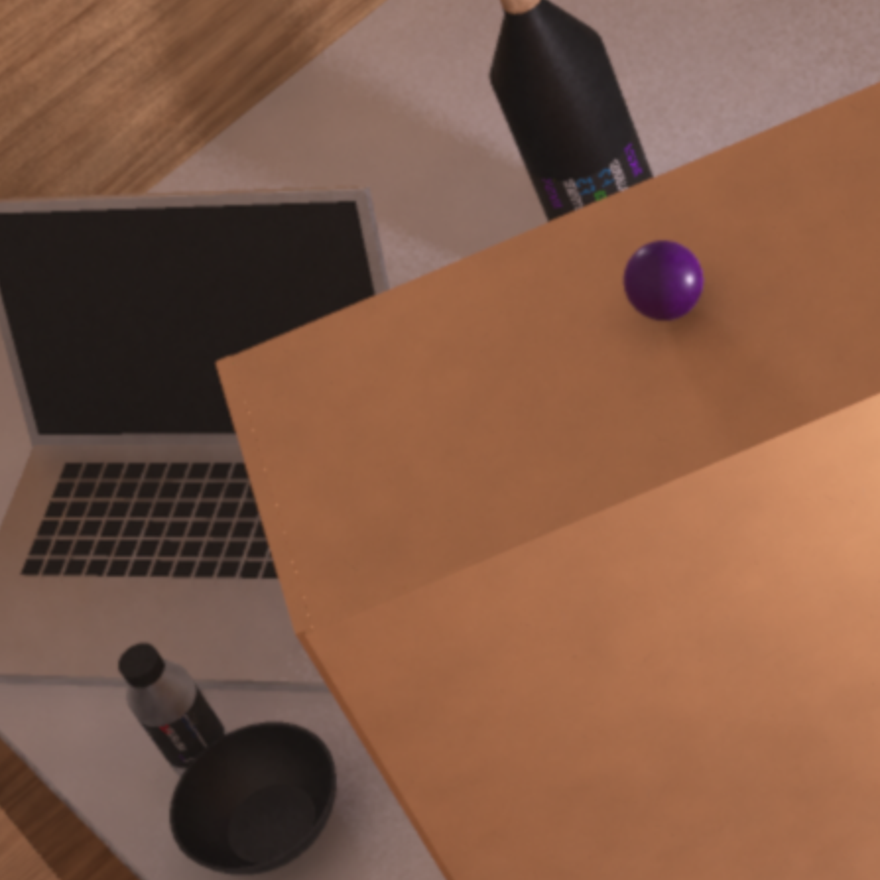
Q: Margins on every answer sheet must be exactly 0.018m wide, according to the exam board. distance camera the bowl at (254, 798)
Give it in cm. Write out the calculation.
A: Real size ≈ 11.5 cm
Opposite edges: (172, 799), (333, 799)
Apparent size = 333 - 172 = 161 px
Focal length ≈ 2900 px
Distance from the camera = focal length · real size / apparent size = 2900 · 11.5 / 161 = 207.1 cm
